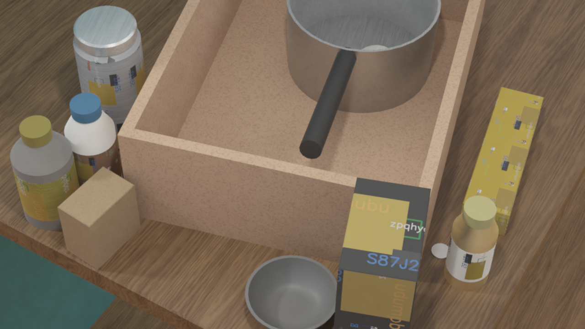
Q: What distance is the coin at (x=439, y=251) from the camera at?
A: ~113.1 centimeters
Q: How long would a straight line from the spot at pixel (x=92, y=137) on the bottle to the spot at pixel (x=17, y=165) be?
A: ~7.6 centimeters
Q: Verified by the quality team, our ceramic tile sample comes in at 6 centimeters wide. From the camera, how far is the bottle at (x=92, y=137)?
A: ~110.5 centimeters
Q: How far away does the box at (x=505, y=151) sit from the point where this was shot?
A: ~117.8 centimeters
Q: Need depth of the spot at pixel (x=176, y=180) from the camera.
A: ~109.6 centimeters
